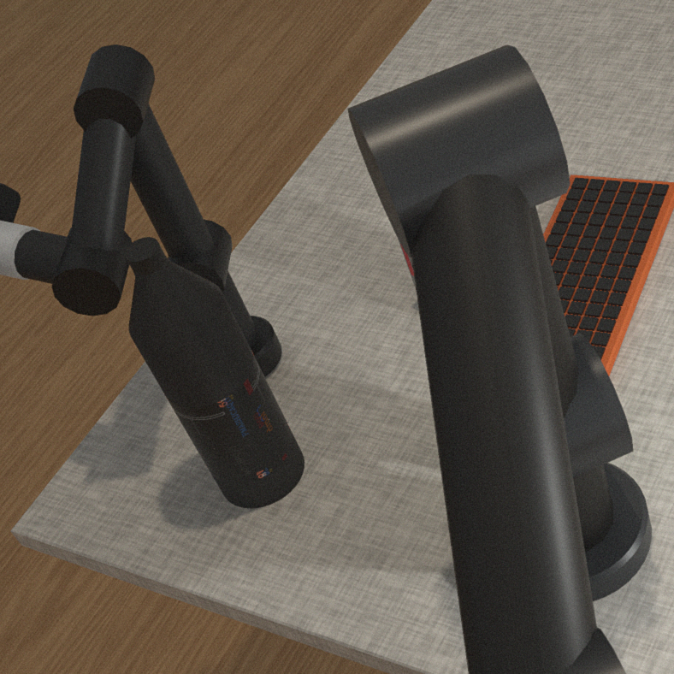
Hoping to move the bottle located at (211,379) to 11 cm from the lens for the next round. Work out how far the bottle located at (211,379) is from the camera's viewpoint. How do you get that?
Physical size: about 8.5 cm
Edges: (163, 392), (250, 349)
Size in the image = sqrt((250 - 163)^2 + (392 - 349)^2) = 97 px
Focal length: about 1360 px
Depth = focal length * physical size / size in the image = 1360 * 8.5 / 97 = 119.2 cm
